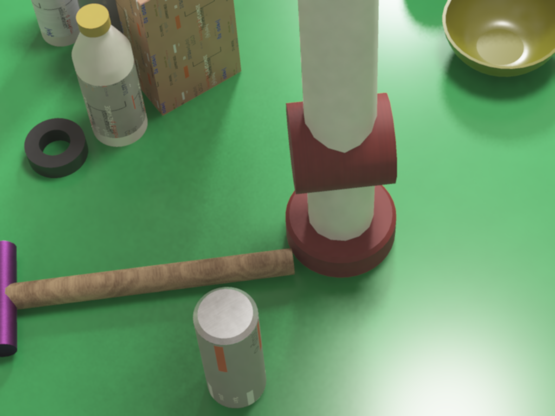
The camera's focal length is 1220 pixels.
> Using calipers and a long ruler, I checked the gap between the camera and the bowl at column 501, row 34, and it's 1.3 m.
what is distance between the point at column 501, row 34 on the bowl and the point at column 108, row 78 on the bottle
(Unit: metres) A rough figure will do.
0.43 m
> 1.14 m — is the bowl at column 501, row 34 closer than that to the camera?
no
